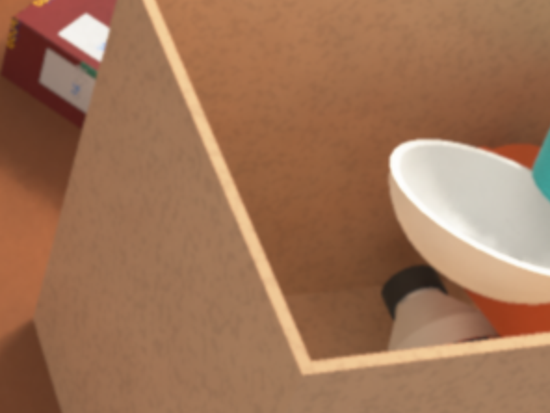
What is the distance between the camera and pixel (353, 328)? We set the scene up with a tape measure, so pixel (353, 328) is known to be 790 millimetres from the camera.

That's 790 millimetres.

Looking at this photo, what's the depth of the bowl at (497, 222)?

Depth: 662 millimetres.

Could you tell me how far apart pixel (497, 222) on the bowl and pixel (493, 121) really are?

Straight line: 94 millimetres.

